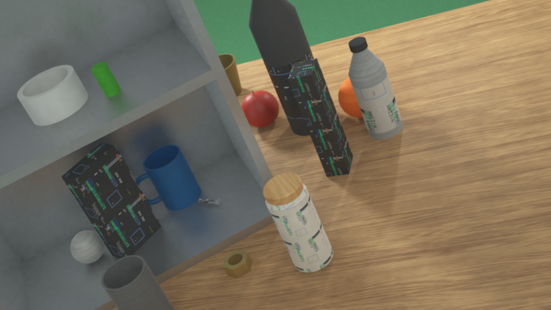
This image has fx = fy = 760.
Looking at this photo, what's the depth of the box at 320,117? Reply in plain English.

Measured from the camera, the box at 320,117 is 123.2 centimeters away.

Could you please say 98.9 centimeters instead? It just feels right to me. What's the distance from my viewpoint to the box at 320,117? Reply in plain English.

The box at 320,117 has a depth from the camera of 123.2 centimeters.

